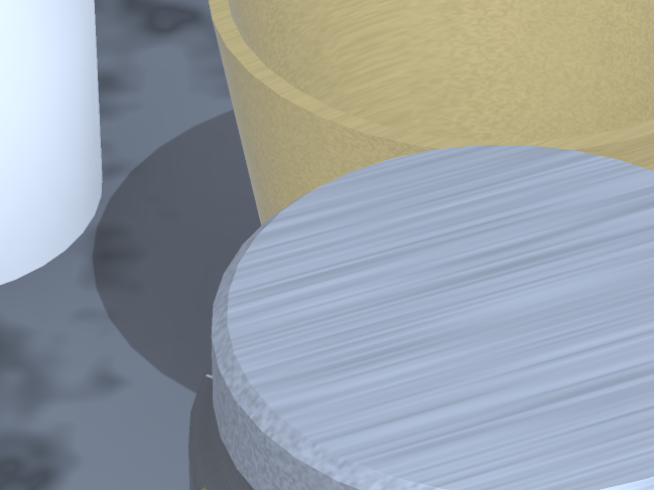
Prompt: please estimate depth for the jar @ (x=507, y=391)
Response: 18.1 inches

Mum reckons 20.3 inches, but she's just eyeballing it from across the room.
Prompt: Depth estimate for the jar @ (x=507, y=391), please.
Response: 18.1 inches

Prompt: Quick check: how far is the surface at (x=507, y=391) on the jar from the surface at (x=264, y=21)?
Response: 6.1 inches

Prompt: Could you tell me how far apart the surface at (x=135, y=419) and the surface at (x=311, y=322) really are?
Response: 5.9 inches

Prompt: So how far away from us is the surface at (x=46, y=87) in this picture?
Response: 24.8 inches

